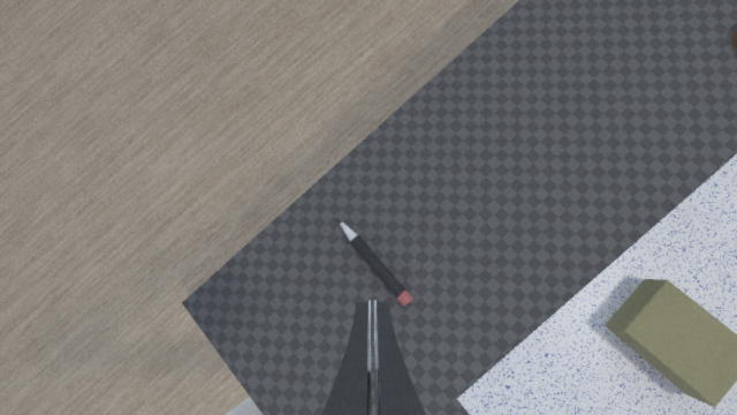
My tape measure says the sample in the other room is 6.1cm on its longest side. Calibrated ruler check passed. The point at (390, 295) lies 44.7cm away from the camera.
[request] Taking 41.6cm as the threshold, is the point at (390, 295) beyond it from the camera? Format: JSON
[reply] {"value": true}
